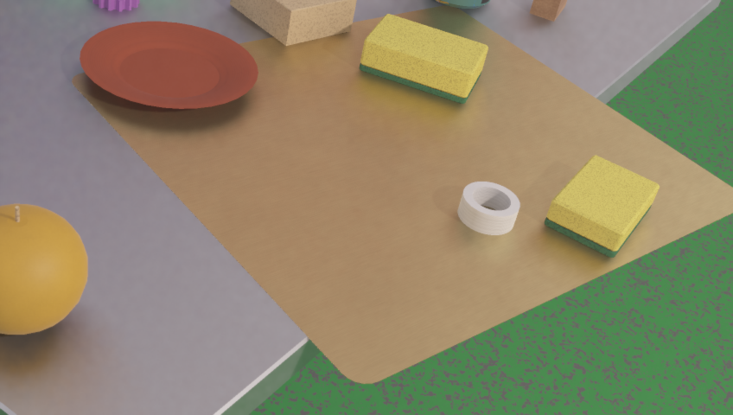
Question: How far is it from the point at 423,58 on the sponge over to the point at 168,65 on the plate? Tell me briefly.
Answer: About 0.24 meters apart.

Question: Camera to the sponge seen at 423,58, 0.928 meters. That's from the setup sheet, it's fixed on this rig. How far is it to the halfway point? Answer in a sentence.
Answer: That would be 0.464 meters.

